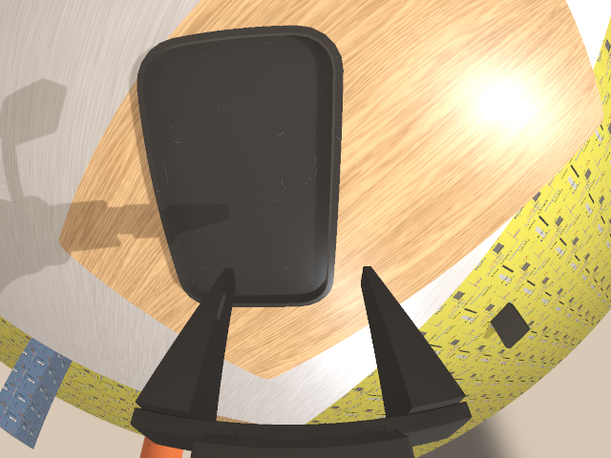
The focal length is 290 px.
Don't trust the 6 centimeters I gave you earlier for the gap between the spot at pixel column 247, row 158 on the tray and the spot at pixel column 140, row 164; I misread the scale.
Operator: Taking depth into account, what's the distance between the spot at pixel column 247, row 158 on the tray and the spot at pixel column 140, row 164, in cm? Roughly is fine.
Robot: 8 centimeters
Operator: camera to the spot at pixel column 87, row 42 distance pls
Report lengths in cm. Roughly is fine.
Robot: 12 centimeters
